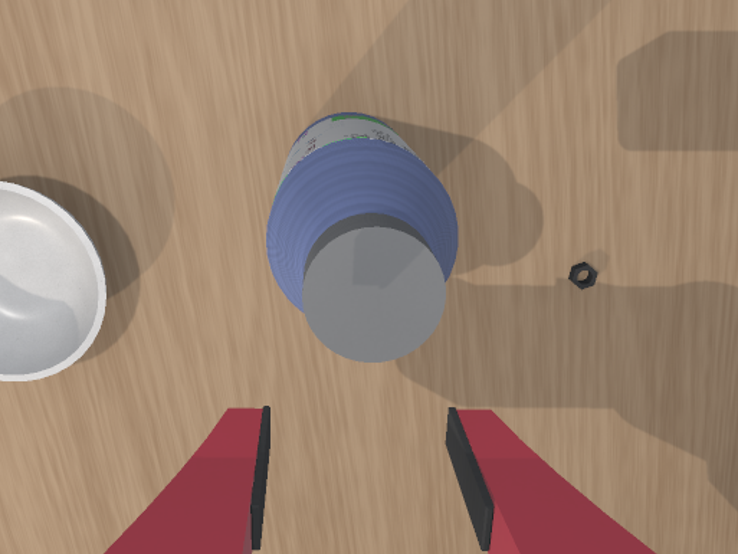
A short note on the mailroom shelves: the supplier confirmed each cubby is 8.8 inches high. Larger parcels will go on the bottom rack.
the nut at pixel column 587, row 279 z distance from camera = 12 inches.
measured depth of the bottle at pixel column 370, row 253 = 5.7 inches.
